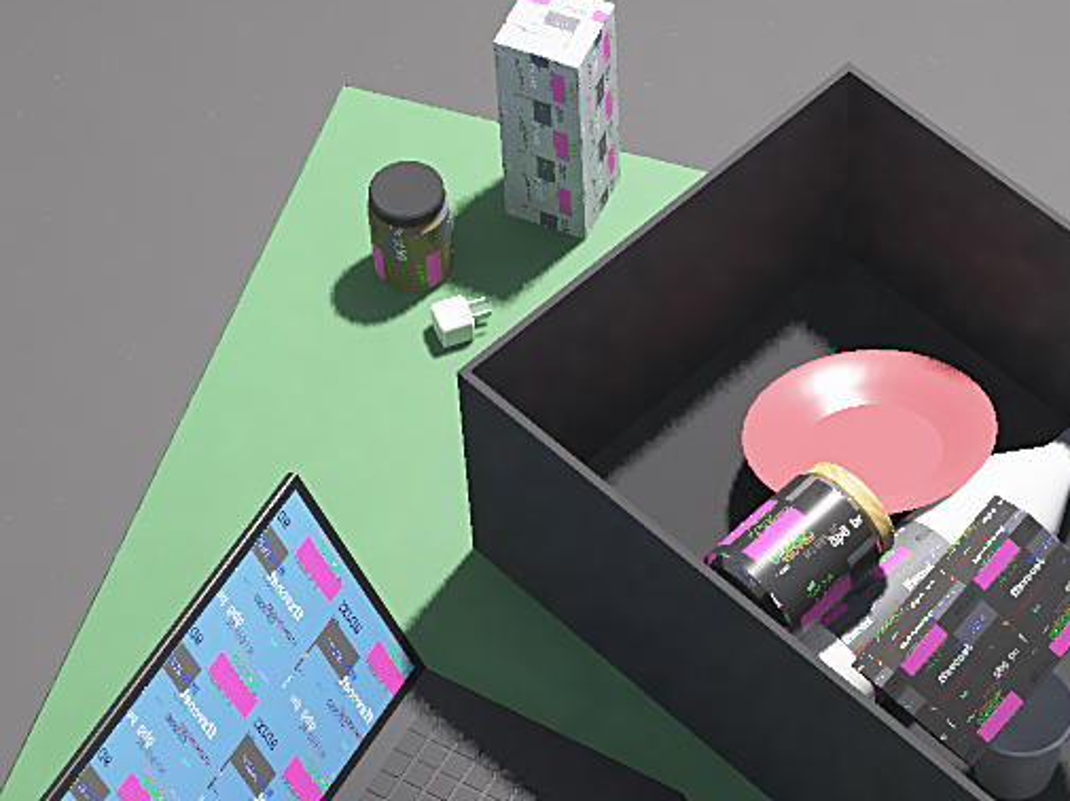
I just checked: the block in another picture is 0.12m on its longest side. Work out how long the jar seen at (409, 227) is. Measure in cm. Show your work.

Depth ≈ 303.1 cm
Edges: (403, 161), (417, 292)
Apparent size = √((417 − 403)² + (292 − 161)²) = 132 px
Focal length ≈ 3920 px
Physical size = depth × apparent size / focal length = 303.1 × 132 / 3920 = 10.2 cm
